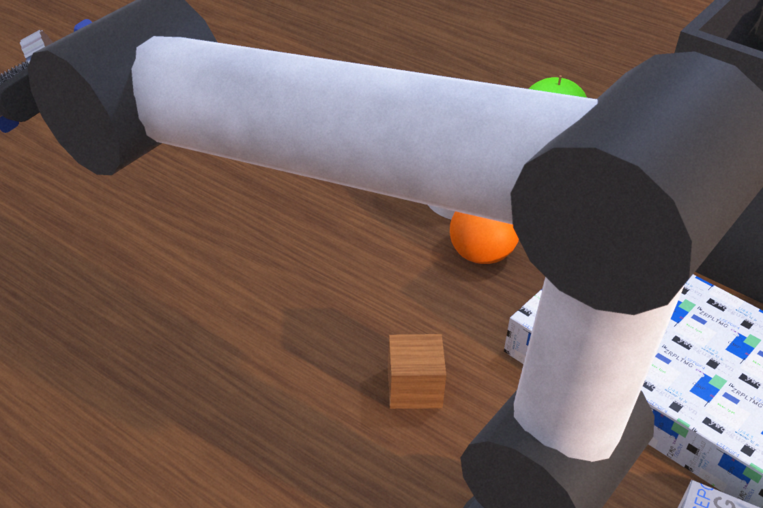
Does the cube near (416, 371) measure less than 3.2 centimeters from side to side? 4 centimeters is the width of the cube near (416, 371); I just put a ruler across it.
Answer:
No.
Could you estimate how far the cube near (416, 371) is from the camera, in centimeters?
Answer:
62.9 centimeters.
